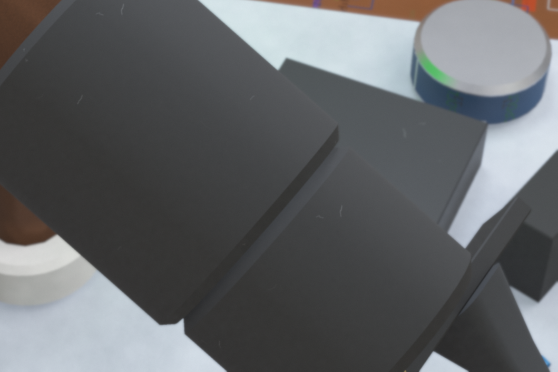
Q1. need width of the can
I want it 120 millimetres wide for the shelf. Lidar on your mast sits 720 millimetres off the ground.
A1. Just about 85 millimetres.

